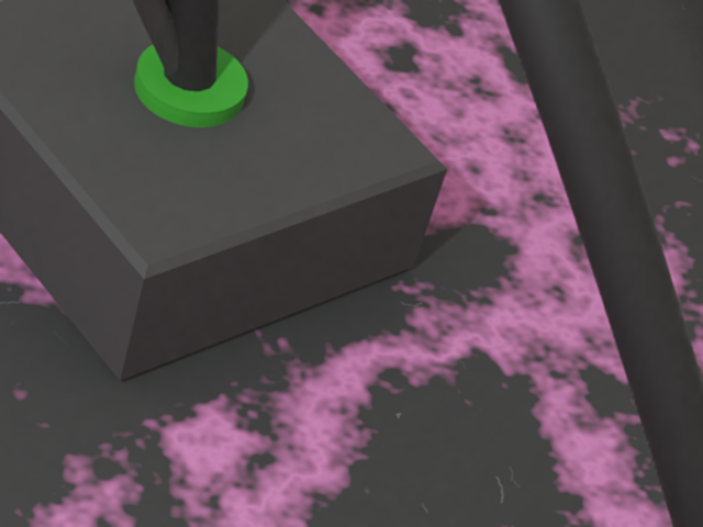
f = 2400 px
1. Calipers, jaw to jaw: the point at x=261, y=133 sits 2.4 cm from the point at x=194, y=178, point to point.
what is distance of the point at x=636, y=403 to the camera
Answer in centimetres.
41.5
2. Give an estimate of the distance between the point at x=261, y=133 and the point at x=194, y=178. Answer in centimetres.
2.4
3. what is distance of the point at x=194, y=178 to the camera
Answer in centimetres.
53.2
